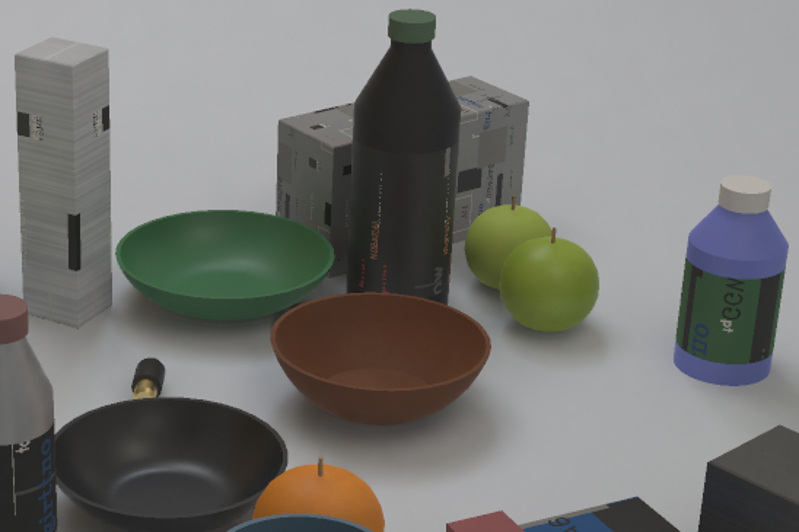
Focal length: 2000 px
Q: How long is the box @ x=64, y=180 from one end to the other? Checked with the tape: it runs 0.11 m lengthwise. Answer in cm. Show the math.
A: Physical size = 11.0 cm (as stated)
There's nothing to calculate: the length is 11.0 cm.
